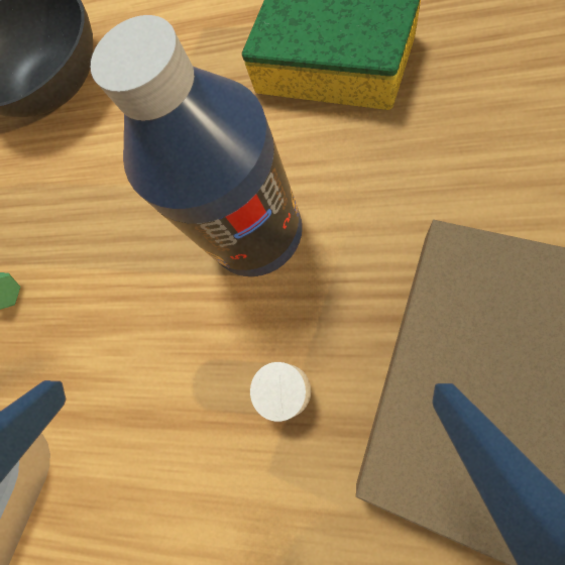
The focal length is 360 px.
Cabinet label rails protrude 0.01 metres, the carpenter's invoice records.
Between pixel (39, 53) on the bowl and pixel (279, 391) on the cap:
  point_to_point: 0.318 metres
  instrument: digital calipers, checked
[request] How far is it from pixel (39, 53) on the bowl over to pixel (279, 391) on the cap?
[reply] 0.318 metres
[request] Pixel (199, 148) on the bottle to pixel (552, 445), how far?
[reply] 0.161 metres
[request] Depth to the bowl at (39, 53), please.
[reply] 0.278 metres
